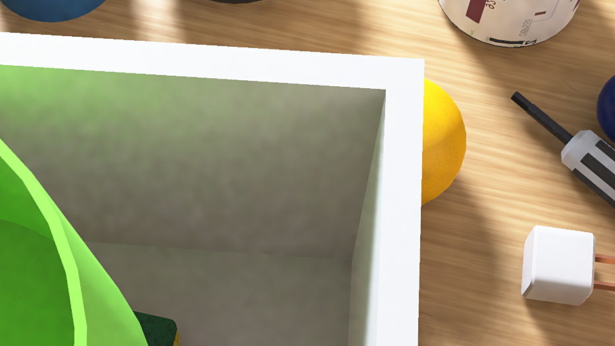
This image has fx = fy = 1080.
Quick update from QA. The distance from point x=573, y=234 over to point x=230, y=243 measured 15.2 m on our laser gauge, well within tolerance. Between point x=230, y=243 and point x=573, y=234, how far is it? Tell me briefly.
15.2 m can't be right. It looks like about 15.2 cm.
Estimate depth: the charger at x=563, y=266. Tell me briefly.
47.5 cm, roughly.
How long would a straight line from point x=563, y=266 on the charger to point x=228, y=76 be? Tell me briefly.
Just about 20.3 cm.
